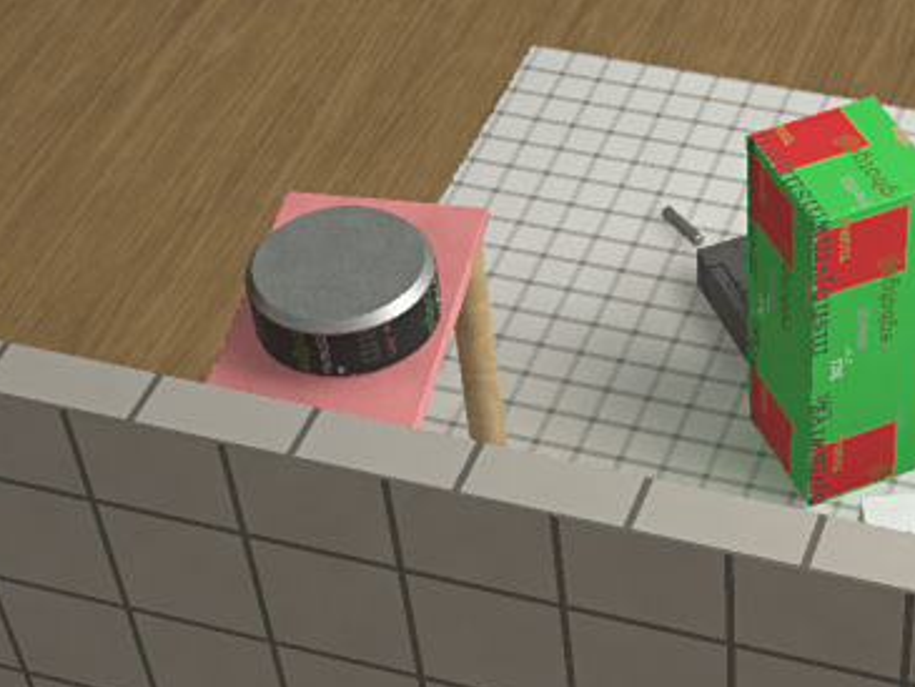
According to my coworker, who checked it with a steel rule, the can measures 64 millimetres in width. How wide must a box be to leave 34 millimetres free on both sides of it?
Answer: 132 millimetres
